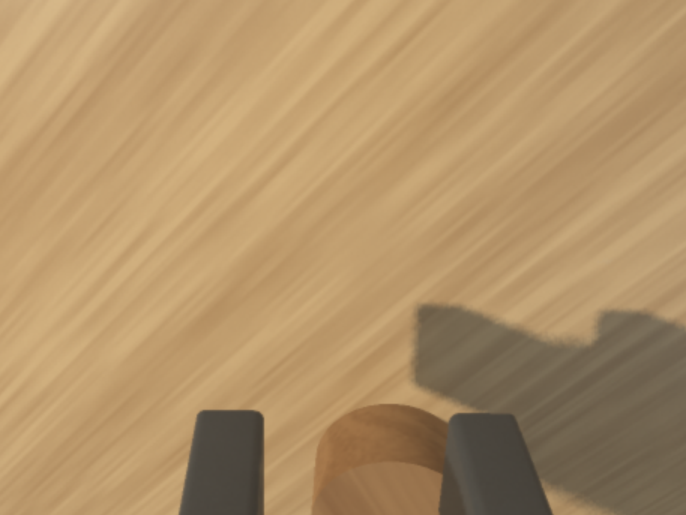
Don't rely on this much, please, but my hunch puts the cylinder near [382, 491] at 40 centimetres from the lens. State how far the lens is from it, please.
19 centimetres
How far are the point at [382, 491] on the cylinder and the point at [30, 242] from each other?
10 centimetres
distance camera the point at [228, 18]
16 centimetres
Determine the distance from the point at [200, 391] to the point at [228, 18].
9 centimetres
